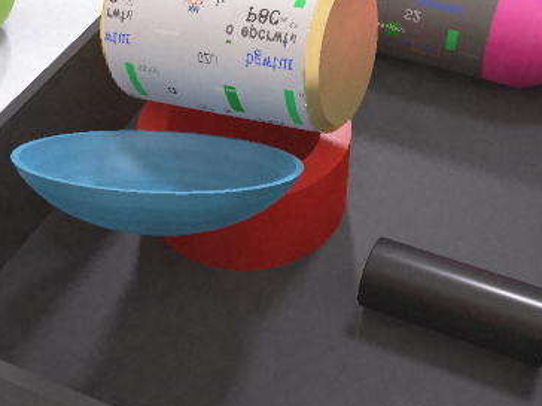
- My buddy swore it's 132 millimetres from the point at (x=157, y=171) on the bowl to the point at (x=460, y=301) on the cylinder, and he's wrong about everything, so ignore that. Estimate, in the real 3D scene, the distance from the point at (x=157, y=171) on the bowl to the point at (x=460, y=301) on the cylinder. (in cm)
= 14.8
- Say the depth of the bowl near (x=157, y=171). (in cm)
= 42.4
